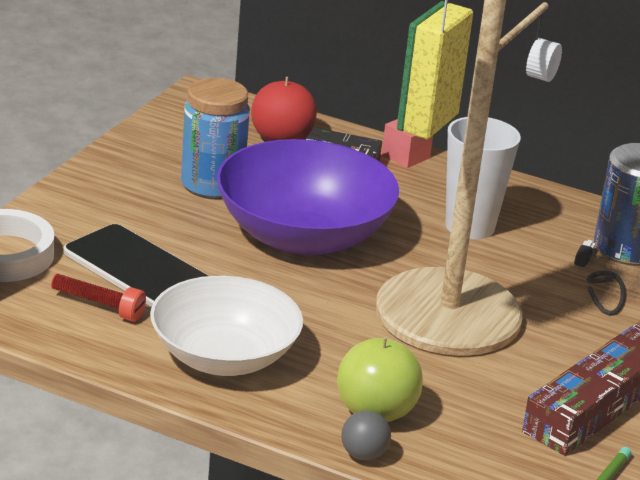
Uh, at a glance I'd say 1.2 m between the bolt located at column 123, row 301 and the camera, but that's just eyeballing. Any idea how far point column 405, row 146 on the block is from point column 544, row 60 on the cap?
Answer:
0.32 m
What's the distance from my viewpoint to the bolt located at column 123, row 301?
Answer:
1.6 m
